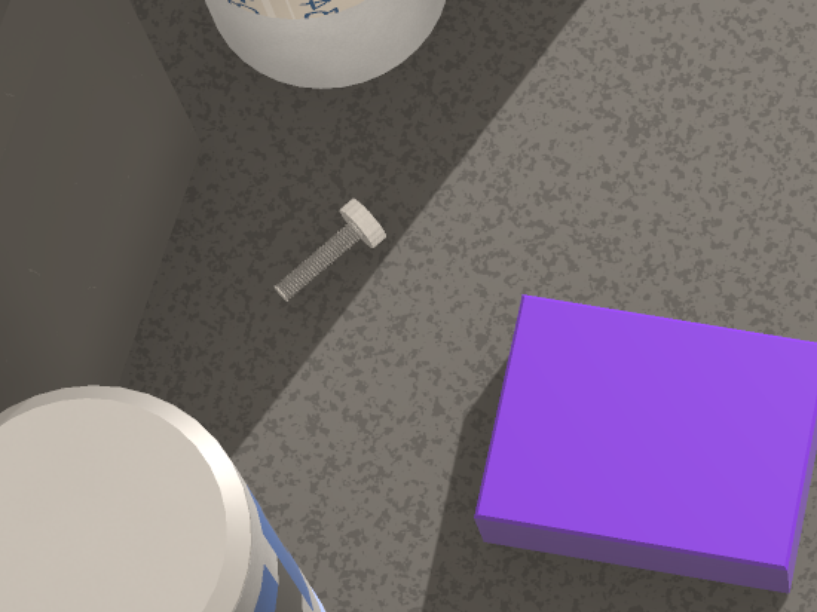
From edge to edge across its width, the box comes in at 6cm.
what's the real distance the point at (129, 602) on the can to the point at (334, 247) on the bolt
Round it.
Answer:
14cm
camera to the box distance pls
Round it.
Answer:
62cm
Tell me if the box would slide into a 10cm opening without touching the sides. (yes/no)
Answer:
Yes
